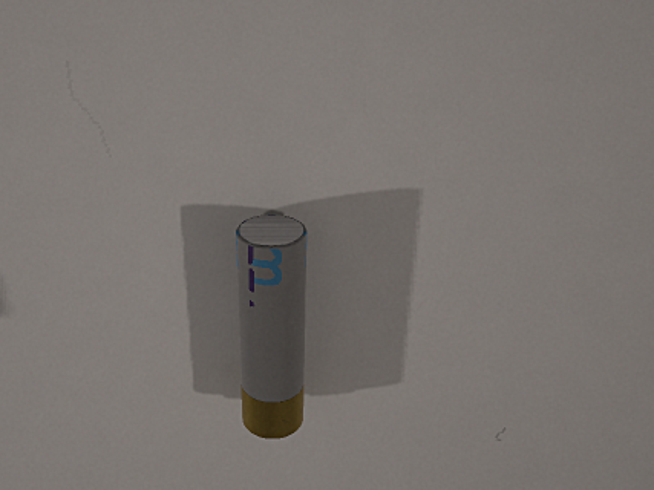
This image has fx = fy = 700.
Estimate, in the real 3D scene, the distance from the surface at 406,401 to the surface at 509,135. About 7.1 centimetres
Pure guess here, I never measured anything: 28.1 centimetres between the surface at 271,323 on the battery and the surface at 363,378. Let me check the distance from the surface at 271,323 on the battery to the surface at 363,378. About 3.8 centimetres
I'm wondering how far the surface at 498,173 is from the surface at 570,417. About 7.2 centimetres
